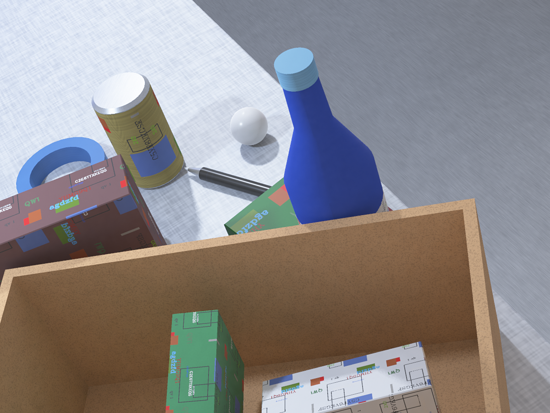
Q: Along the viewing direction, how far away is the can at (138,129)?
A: 1.114 m
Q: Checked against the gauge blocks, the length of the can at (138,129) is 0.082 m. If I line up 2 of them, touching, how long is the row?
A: 0.164 m
